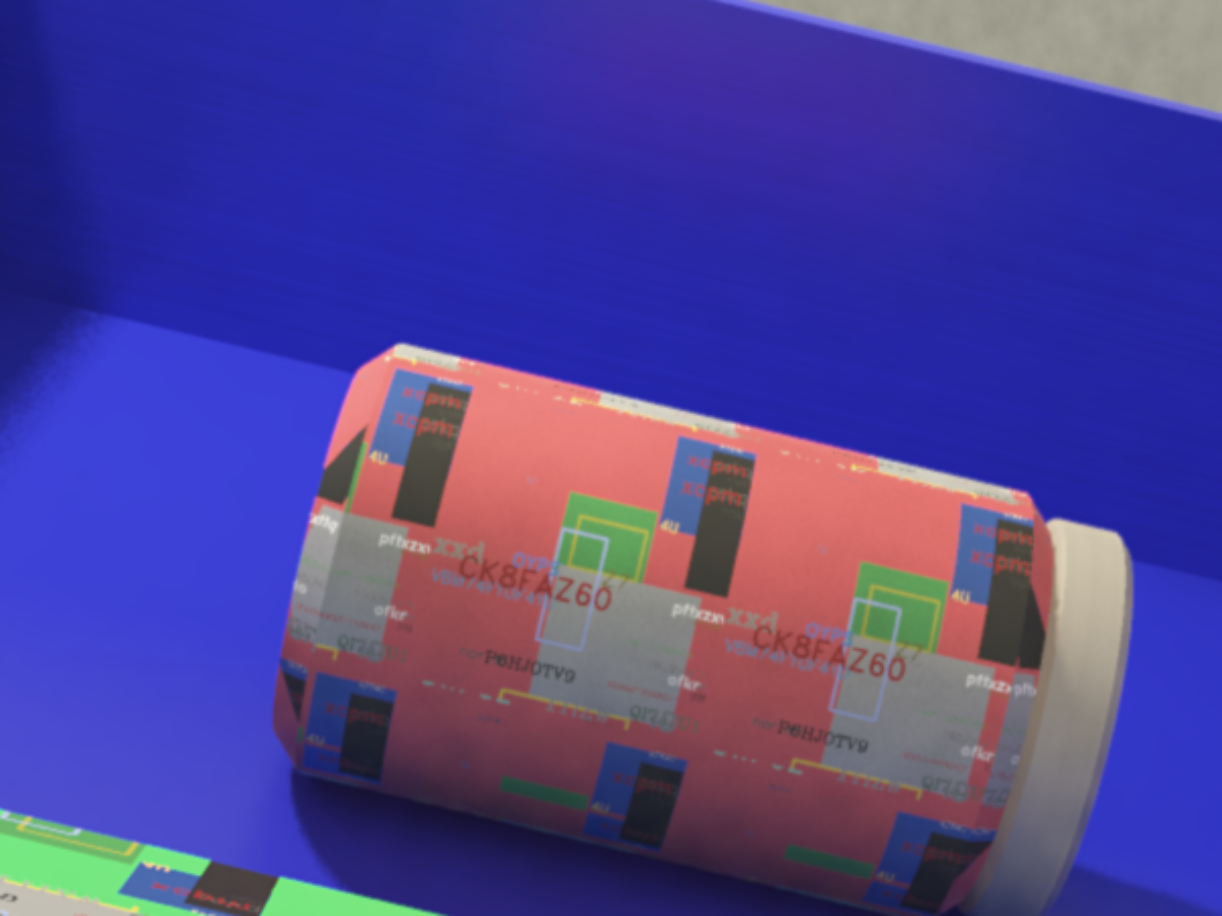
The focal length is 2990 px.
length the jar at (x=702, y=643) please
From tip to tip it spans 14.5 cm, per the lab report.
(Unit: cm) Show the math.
Real span = 14.5 cm (given)
No estimate is needed, so the answer is 14.5 cm.
